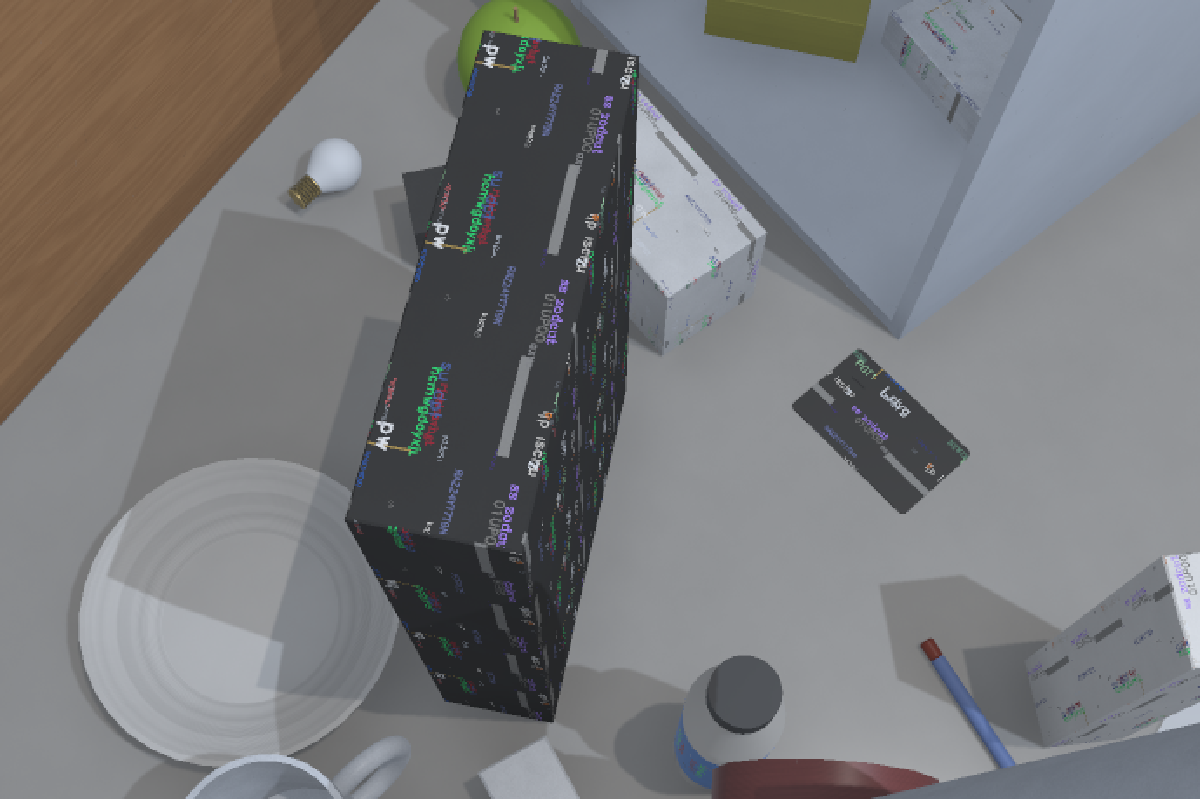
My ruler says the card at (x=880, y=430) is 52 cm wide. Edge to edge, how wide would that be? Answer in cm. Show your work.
52 cm can't be right, so I'll go by the picture.
Distance ≈ 72.0 cm
Edge pixels: (848, 463), (912, 399)
Span in pixels = √((912 - 848)² + (463 - 399)²) = 91 px
Focal length ≈ 1320 px
Real span = distance · span in pixels / focal length = 72.0 · 91 / 1320 = 5.0 cm
